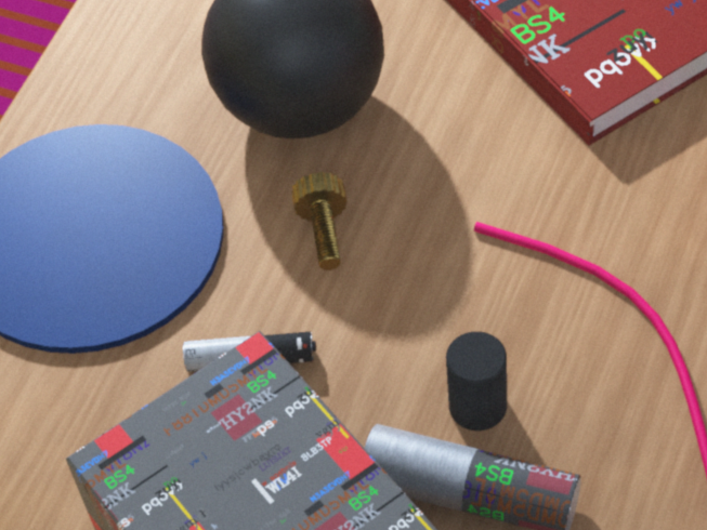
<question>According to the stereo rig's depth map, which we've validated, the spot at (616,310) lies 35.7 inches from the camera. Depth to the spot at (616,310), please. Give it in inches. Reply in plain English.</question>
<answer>It's 35.7 inches.</answer>
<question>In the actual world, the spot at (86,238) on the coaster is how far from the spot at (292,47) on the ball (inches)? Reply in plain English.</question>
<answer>Straight line: 5.6 inches.</answer>
